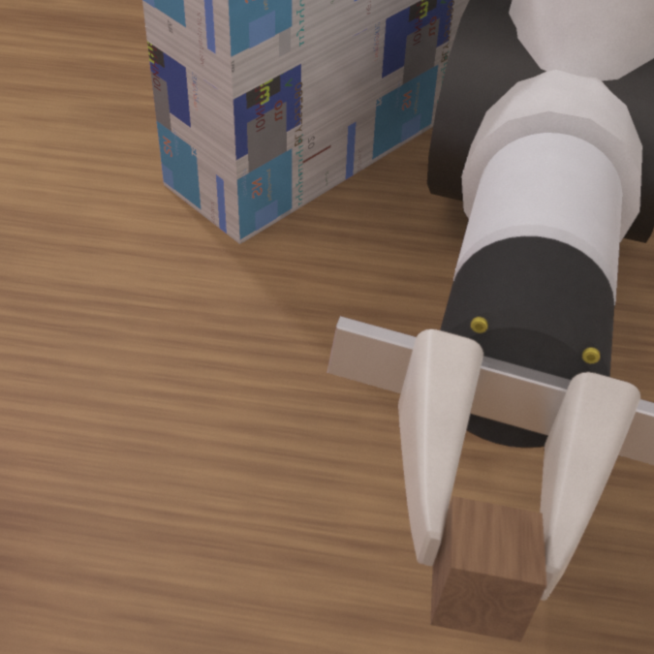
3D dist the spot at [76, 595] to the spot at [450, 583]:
17.5 cm
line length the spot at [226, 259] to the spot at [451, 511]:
25.5 cm
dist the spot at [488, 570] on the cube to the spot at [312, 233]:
28.2 cm
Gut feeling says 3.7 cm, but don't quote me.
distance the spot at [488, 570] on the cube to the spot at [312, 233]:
28.2 cm
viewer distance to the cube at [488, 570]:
26.3 cm
